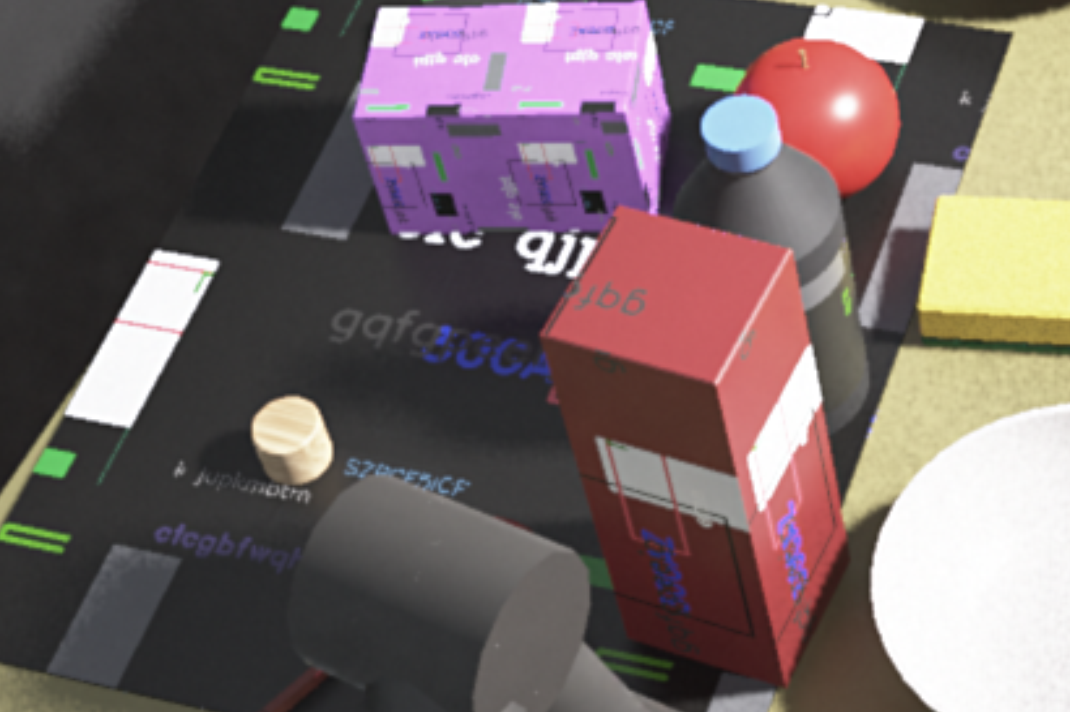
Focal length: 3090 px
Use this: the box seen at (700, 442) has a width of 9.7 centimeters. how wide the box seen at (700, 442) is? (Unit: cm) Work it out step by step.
Actual size = 9.7 cm, as given
No estimate is needed, so the answer is 9.7 cm.
